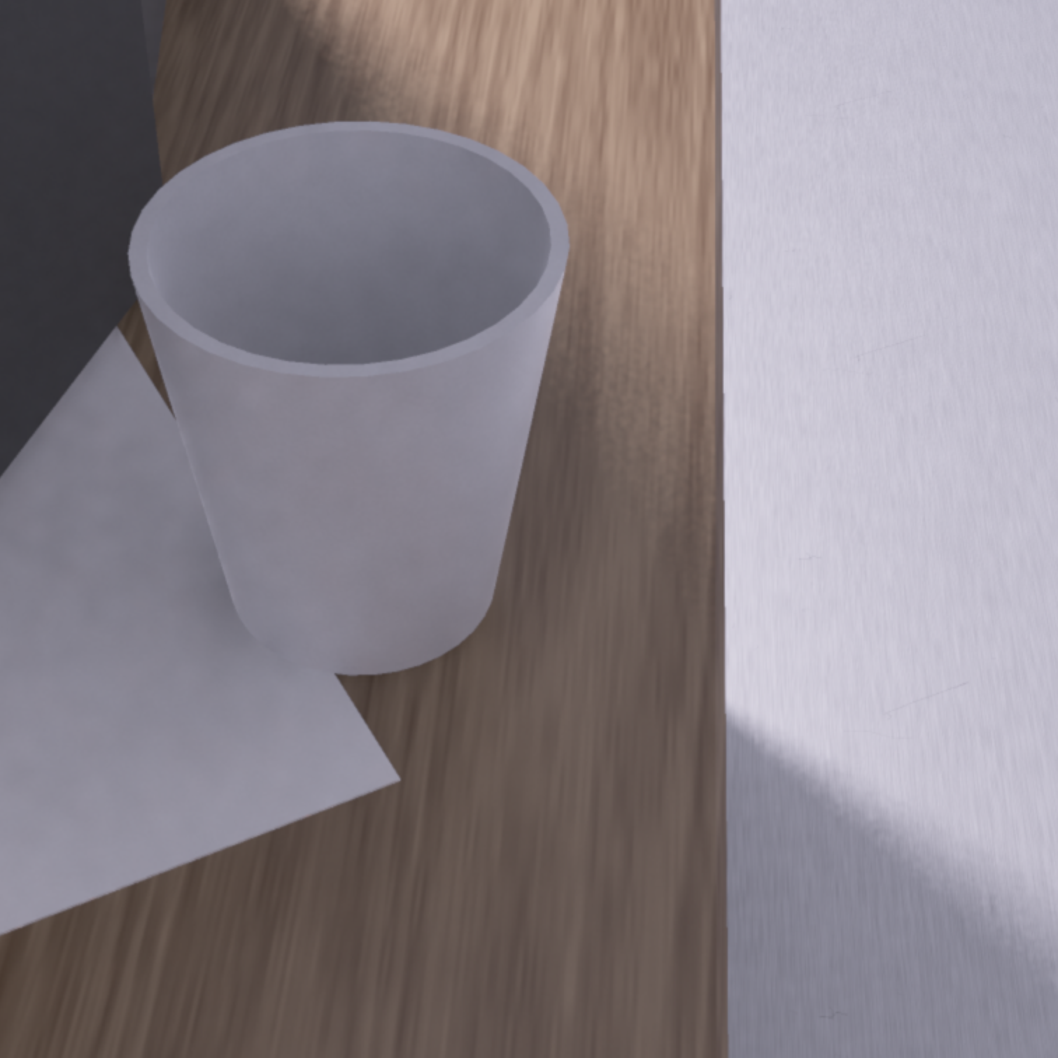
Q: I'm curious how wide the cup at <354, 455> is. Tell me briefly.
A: Around 6.5 cm, I'd say.
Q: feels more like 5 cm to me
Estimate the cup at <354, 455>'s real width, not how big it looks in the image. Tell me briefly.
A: Roughly 6.5 cm.
